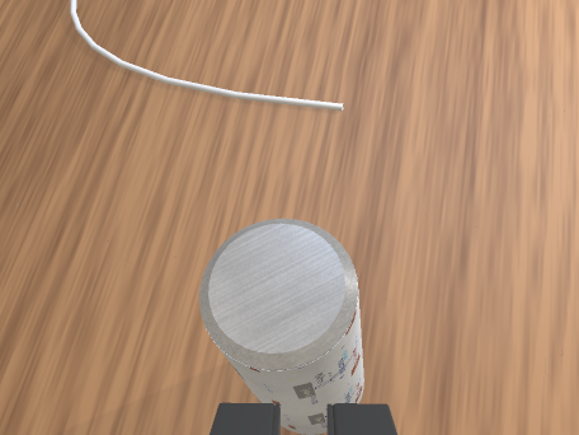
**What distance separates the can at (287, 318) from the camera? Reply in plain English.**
Around 0.204m.

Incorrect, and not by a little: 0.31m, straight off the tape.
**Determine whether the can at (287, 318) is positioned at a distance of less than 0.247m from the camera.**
No.

